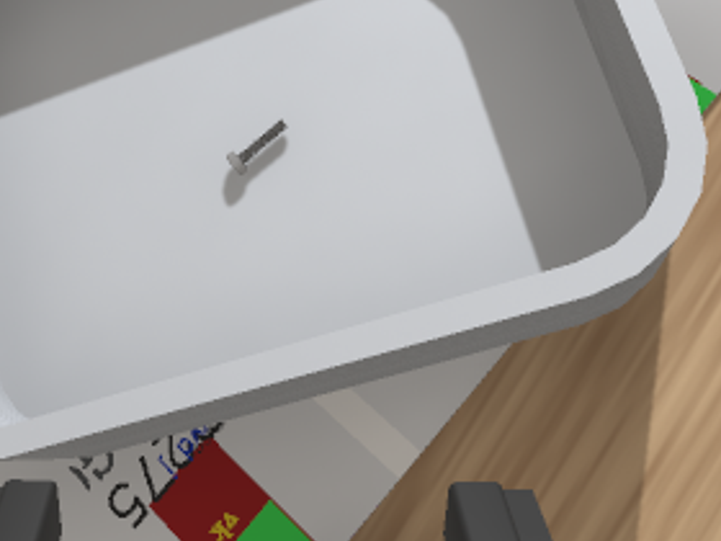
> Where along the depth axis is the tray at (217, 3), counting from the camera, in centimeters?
28.2 centimetres
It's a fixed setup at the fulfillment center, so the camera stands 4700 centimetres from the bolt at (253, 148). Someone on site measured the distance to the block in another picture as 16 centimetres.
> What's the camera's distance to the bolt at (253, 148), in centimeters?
About 26.4 centimetres, going by the photo. Is 4700 centimetres a typo?
